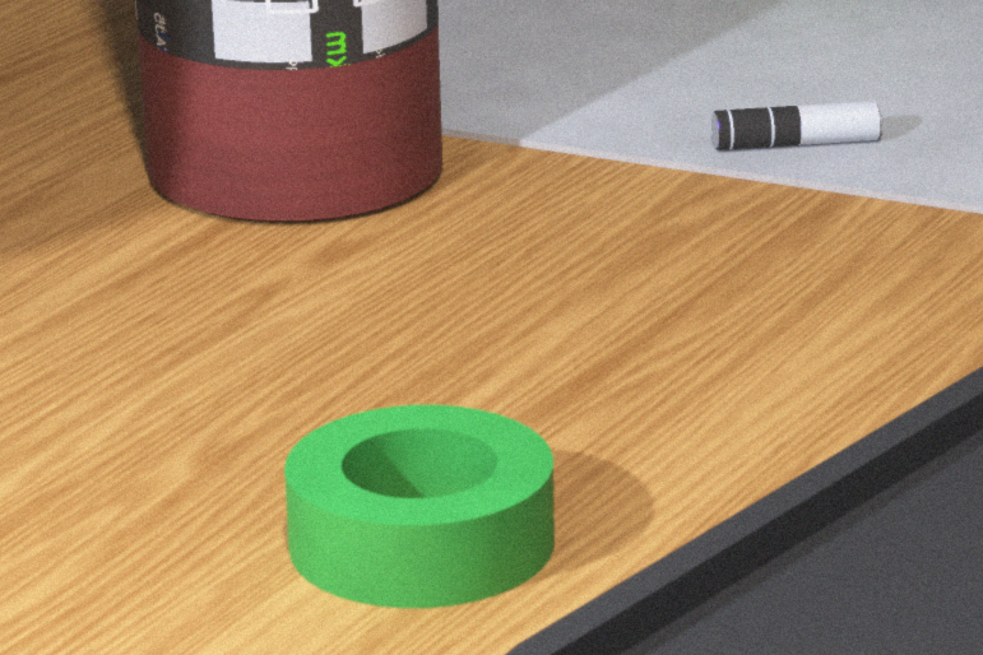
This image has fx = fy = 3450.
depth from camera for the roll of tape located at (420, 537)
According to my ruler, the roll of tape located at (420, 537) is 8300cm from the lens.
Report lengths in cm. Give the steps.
8300cm can't be right, so I'll go by the picture.
Physical size ≈ 5.4 cm
Endpoints: (287, 511), (553, 501)
Size in the image = √((553 − 287)² + (511 − 501)²) = 266 px
Depth = focal length × physical size / size in the image = 3450 × 5.4 / 266 = 70.0 cm
